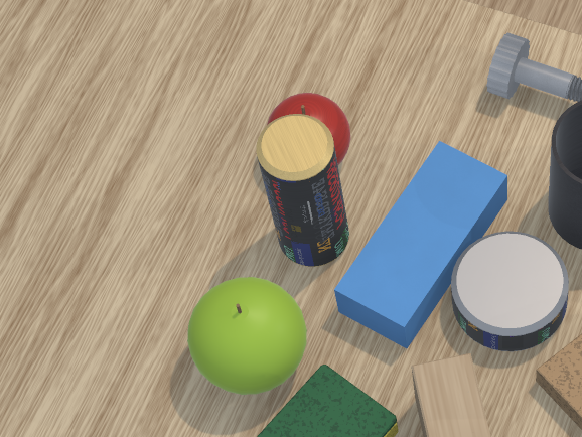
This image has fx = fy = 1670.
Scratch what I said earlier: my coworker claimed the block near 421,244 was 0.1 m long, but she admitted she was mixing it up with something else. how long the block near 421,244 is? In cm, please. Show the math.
Depth ≈ 122.5 cm
Endpoints: (365, 326), (477, 160)
Span in pixels = sqrt((477 - 365)^2 + (326 - 160)^2) = 200 px
Real span = depth * span in pixels / focal length = 122.5 * 200 / 1670 = 14.7 cm
